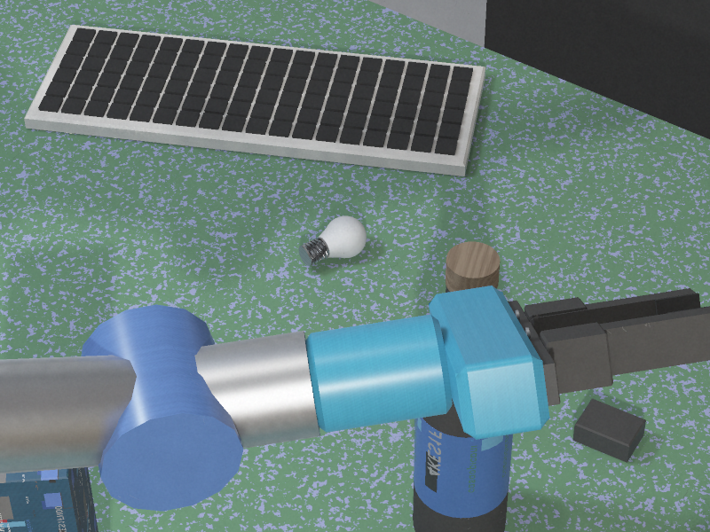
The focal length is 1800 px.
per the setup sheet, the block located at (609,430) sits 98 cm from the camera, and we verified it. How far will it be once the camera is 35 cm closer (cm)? 63 cm
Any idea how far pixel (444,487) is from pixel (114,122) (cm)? 40.4 cm
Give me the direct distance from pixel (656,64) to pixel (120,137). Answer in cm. 97.4 cm
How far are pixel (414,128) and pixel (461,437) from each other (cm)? 35.1 cm
